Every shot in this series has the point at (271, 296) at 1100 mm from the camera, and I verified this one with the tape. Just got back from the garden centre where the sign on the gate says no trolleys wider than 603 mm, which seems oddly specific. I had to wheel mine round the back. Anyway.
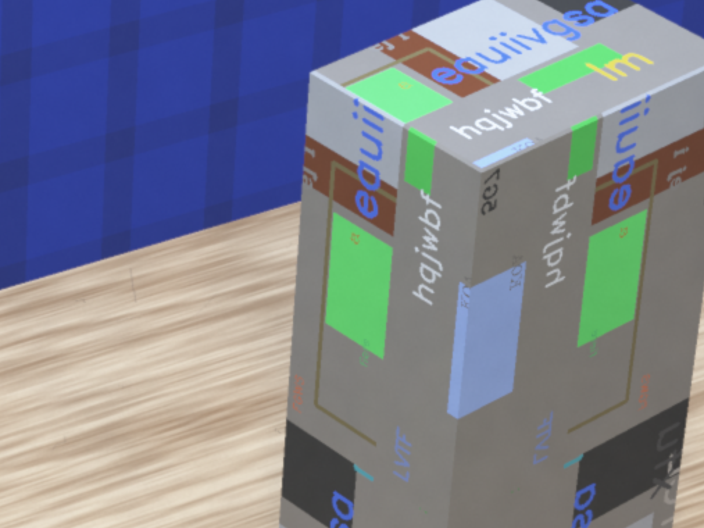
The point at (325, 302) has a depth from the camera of 943 mm.
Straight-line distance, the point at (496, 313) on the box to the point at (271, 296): 194 mm.
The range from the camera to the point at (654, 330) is 964 mm.
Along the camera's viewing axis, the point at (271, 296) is 1100 mm out.
